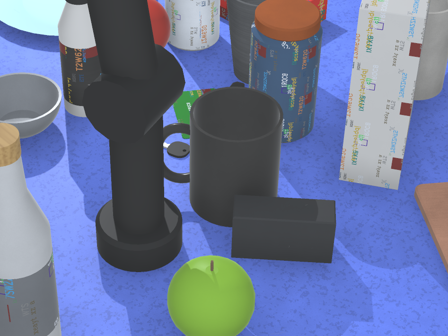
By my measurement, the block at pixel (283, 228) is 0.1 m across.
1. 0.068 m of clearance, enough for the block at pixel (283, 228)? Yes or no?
no
